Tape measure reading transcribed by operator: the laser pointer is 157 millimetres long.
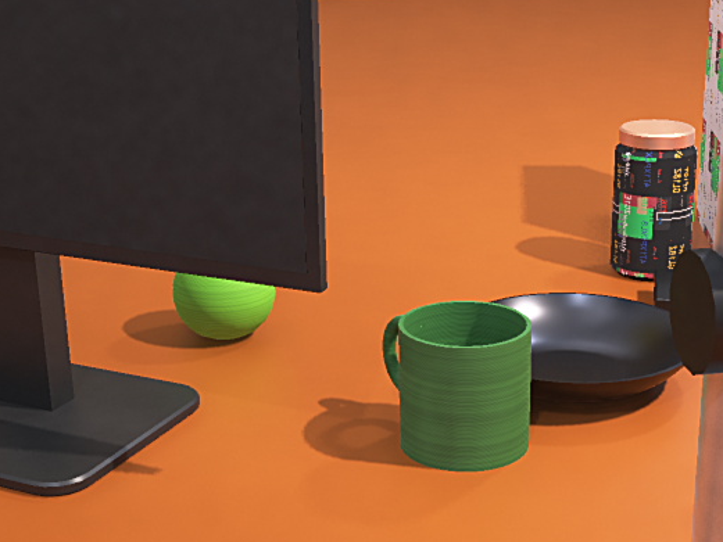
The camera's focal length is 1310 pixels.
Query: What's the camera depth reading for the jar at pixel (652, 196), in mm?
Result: Around 1153 millimetres.
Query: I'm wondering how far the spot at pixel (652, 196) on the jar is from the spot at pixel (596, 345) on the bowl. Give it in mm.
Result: Around 193 millimetres.
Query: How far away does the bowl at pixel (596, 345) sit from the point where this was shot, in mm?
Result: Around 1024 millimetres.
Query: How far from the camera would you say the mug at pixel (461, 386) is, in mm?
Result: Around 822 millimetres.
